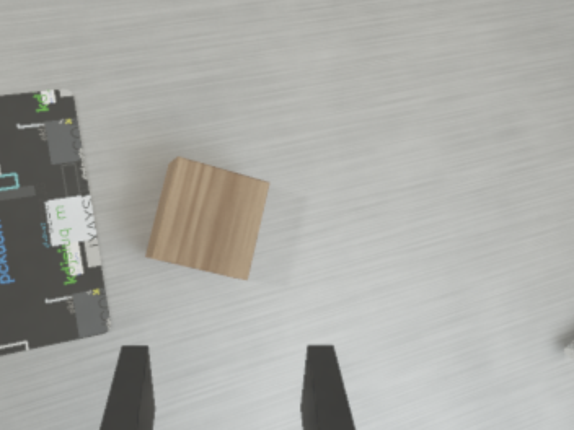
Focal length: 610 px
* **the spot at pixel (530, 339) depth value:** 26.8cm
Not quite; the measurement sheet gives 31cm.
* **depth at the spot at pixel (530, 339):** 31cm
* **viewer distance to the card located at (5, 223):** 22.8cm
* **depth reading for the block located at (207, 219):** 23.3cm
